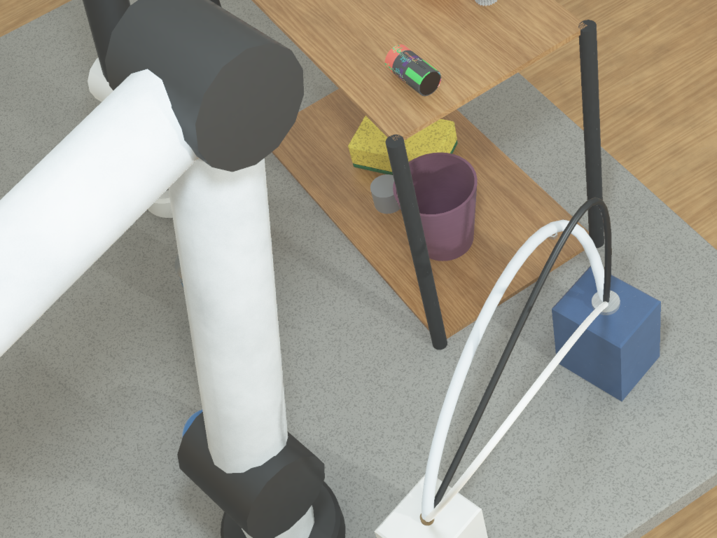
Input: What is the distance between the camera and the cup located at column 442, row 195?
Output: around 1405 mm
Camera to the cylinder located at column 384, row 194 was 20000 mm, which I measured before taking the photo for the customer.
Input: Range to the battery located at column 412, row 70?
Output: around 1103 mm
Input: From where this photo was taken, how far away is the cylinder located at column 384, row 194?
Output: About 1432 mm, going by the photo. Is 20000 mm a typo?
